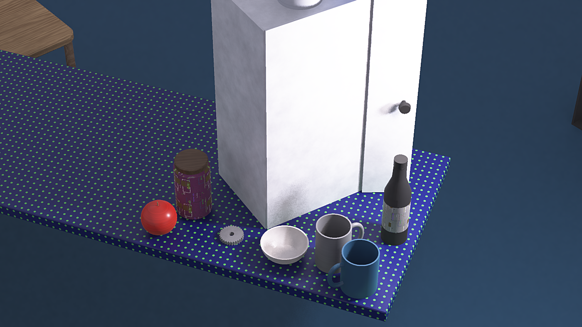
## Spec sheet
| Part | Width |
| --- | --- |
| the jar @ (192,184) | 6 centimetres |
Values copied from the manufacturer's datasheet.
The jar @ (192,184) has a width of 6 centimetres.
